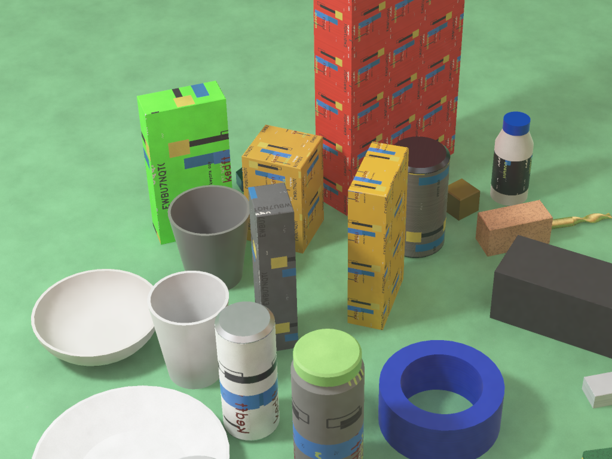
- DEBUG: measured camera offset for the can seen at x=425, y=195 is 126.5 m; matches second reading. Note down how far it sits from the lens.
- I think there's been a mix-up: it looks like 126.5 centimeters, not 126.5 m.
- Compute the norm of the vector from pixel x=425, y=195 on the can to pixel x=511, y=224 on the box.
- 11 centimeters.
